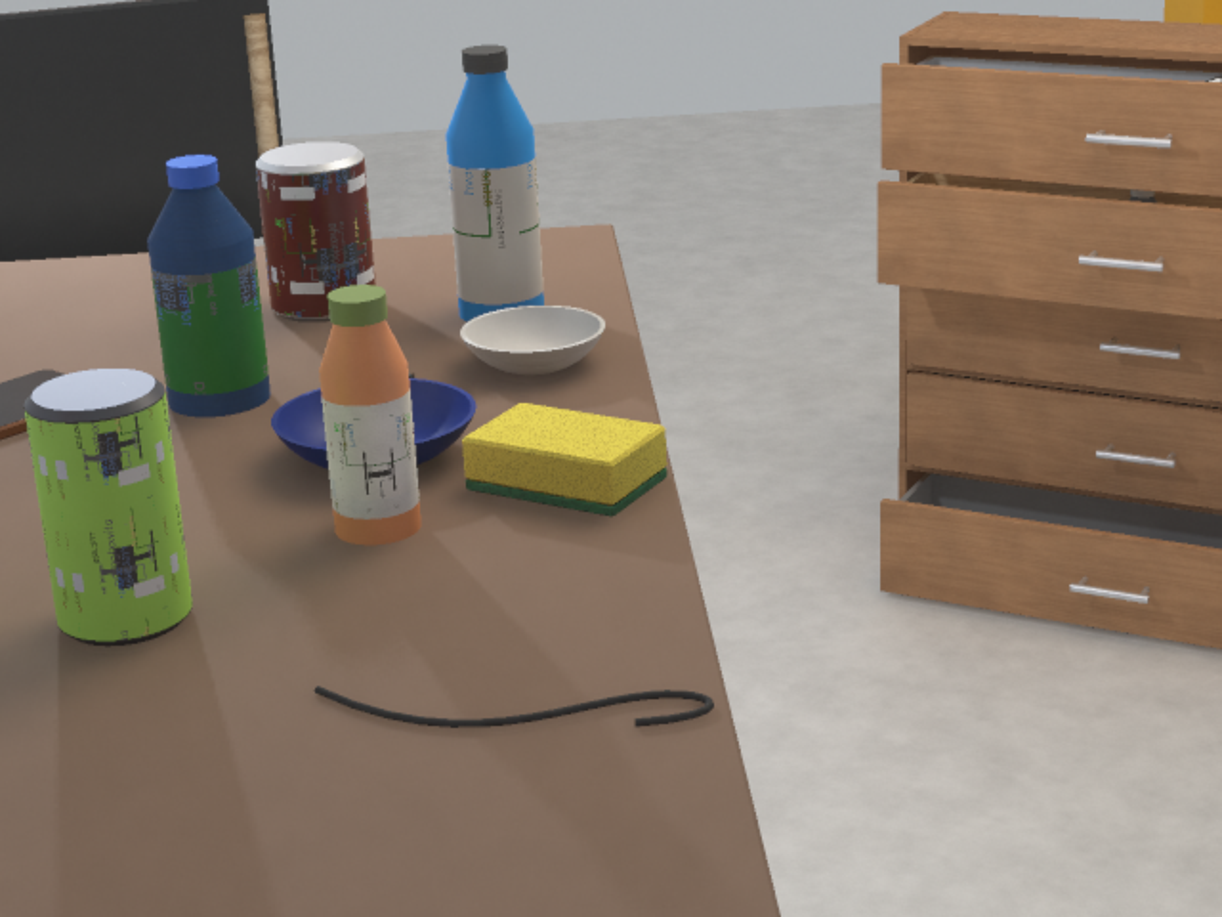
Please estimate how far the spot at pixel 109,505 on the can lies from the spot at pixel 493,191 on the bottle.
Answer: Looks like 0.495m.
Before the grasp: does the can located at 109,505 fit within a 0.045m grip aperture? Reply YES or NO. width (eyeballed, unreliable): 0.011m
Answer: NO
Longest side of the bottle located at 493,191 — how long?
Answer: About 0.175m, I think.
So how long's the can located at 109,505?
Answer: I'd put the can located at 109,505 at 0.132m.
